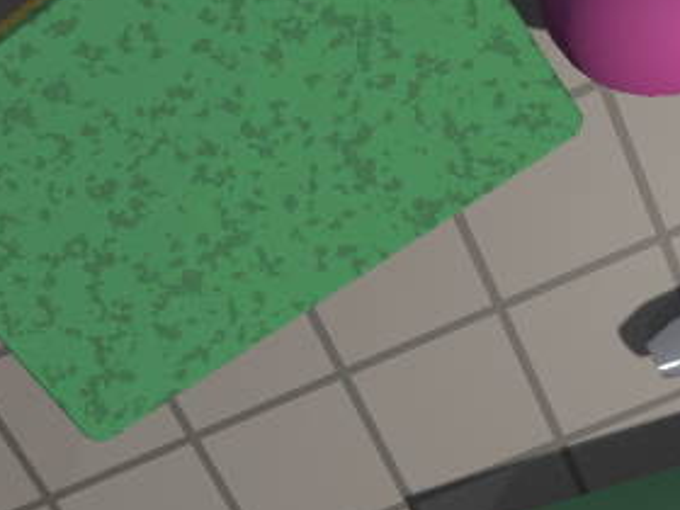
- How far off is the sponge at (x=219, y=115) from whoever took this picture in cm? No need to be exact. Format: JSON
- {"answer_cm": 22}
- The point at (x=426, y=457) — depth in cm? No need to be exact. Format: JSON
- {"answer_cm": 30}
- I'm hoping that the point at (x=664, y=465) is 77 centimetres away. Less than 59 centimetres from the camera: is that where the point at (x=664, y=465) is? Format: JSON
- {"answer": true}
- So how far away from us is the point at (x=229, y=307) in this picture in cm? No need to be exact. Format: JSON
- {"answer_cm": 24}
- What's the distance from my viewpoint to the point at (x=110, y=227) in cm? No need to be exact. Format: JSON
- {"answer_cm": 23}
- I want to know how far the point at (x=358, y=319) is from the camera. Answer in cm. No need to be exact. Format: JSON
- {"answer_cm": 28}
